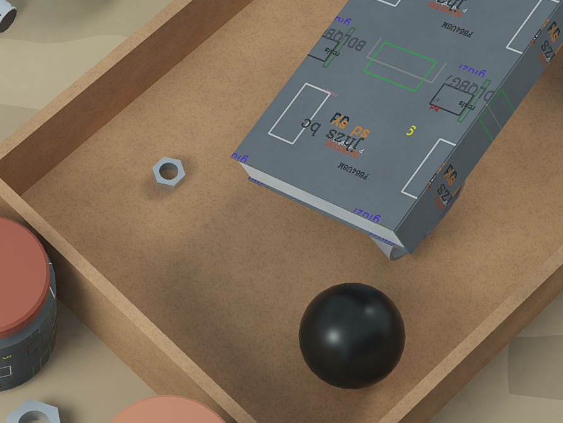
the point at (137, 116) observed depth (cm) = 155
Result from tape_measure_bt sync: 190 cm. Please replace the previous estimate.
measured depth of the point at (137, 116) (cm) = 190
